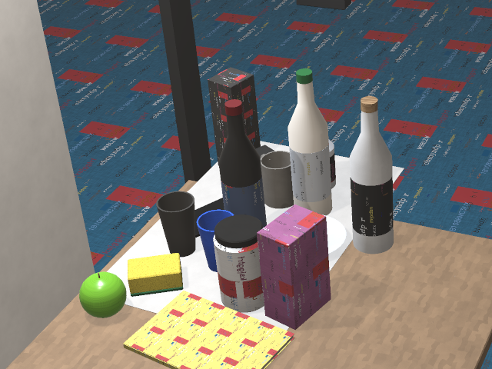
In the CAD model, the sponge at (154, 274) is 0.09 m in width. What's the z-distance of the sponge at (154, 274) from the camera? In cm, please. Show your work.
Actual size = 9.0 cm (your figure)
Edge pixels: (127, 278), (181, 271)
Size in pixels = sqrt((181 - 127)^2 + (278 - 271)^2) = 54 px
Focal length: about 1020 px
Distance = focal length * actual size / size in pixels = 1020 * 9.0 / 54 = 170.0 cm
